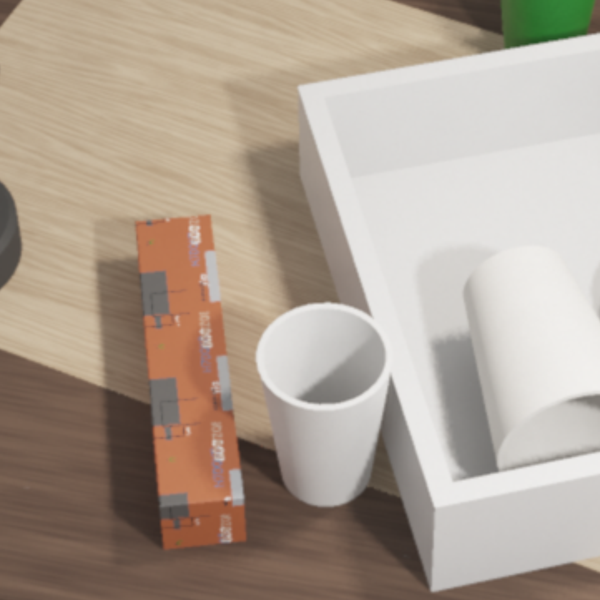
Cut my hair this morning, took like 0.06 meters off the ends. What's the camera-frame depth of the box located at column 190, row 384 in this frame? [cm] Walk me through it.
Actual size ≈ 4.1 cm
Edges: (150, 385), (228, 377)
Apparent size = √((228 − 150)² + (385 − 377)²) = 78 px
Focal length ≈ 2360 px
Depth = focal length × actual size / apparent size = 2360 × 4.1 / 78 = 124.1 cm
